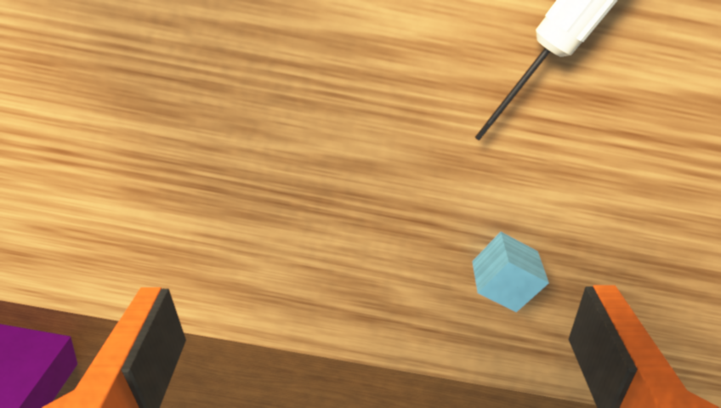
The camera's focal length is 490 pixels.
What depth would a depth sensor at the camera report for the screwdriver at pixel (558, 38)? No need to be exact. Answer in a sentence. It's 21 cm away.
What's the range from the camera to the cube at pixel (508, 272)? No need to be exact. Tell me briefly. Depth: 27 cm.
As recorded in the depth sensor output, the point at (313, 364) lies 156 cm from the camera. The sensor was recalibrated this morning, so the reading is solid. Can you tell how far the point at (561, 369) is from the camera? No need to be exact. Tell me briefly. Depth: 35 cm.
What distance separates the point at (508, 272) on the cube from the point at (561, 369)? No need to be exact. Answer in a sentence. I get 13 cm.
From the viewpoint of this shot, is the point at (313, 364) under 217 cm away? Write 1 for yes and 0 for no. 1
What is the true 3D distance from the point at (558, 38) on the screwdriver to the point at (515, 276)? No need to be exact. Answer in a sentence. I get 13 cm.
